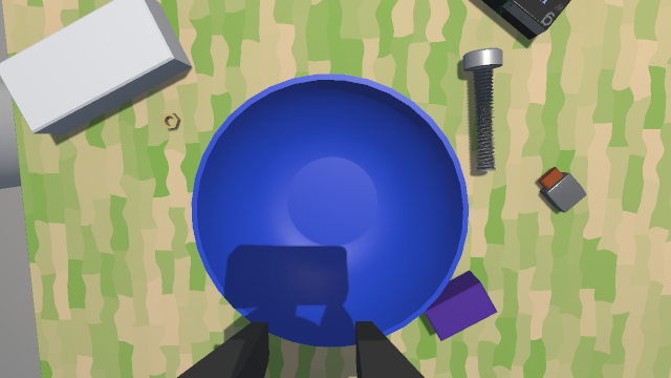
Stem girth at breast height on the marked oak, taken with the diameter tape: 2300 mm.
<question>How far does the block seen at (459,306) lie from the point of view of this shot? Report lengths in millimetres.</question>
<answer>243 mm</answer>
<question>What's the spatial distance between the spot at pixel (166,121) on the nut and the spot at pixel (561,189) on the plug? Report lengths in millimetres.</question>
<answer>261 mm</answer>
